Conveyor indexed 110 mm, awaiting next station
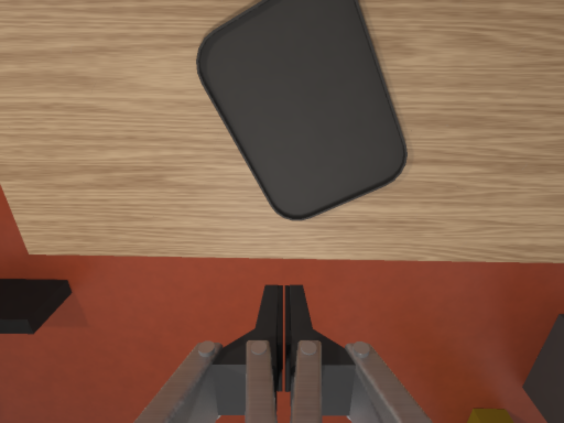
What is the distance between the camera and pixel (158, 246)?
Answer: I'd estimate 474 mm.
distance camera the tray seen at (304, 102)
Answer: It's 379 mm away.
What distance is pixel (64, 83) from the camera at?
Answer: Around 377 mm.
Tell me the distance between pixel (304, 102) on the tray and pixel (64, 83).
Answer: Around 288 mm, point to point.
